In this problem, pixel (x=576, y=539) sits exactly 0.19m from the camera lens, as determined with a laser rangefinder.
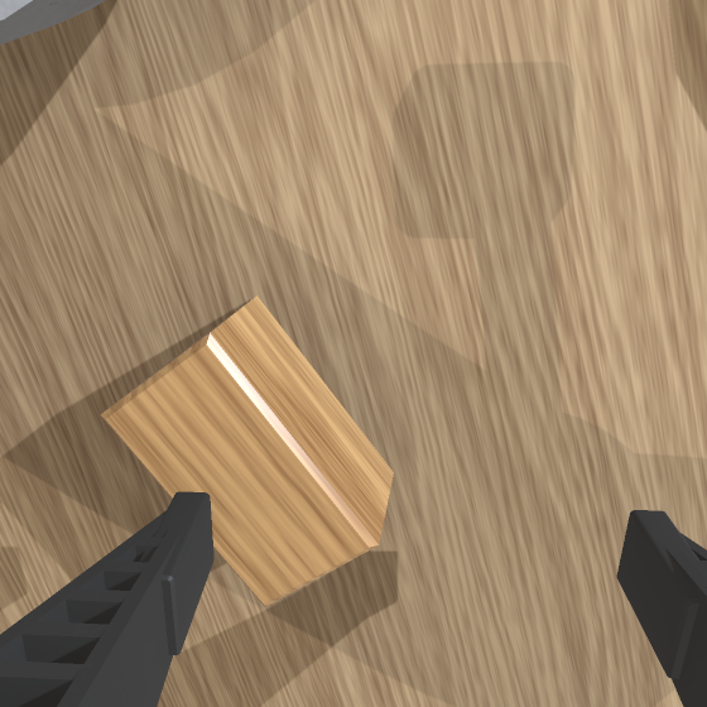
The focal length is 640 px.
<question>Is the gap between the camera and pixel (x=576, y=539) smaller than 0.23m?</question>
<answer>Yes</answer>
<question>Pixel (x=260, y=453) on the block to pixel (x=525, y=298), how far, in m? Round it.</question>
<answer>0.08m</answer>
